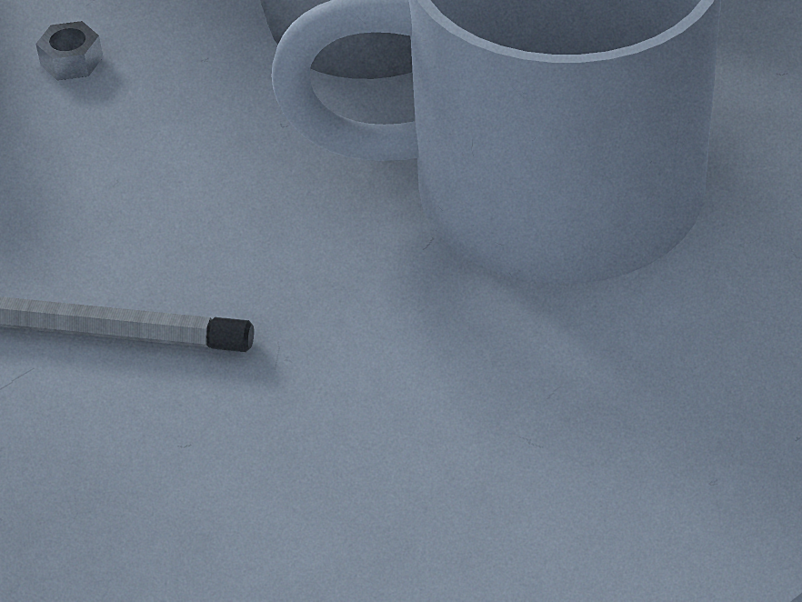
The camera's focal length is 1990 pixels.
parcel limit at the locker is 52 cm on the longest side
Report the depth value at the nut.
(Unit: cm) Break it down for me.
True size ~ 1.8 cm
Edges: (38, 55), (100, 46)
Apparent size = sqrt((100 - 38)**2 + (55 - 46)**2) = 63 px
Depth = focal length * true size / apparent size = 1990 * 1.8 / 63 = 56.9 cm
